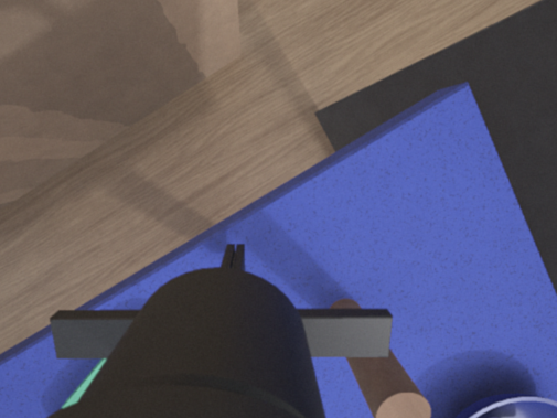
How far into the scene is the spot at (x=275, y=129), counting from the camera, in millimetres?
1024mm
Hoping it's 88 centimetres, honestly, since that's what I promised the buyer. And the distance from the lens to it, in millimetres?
1024mm
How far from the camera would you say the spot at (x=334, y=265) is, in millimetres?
192mm
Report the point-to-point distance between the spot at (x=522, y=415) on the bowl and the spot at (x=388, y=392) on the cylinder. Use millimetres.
190mm
